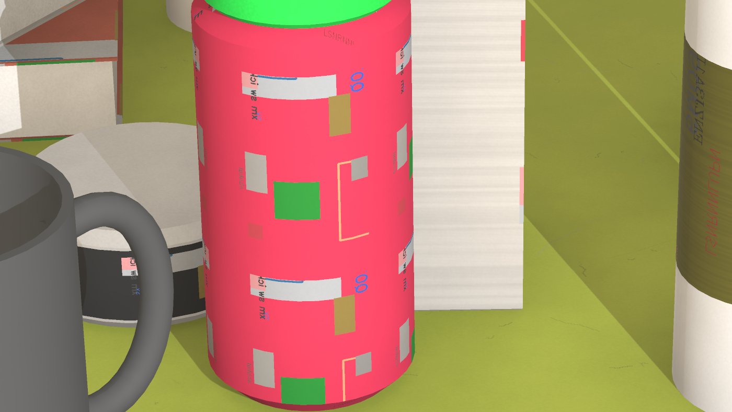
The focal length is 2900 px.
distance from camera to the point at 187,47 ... 43.8 inches.
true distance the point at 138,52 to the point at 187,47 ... 0.7 inches.
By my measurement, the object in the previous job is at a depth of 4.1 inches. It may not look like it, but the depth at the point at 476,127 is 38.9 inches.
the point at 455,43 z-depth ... 38.3 inches.
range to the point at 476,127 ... 38.9 inches.
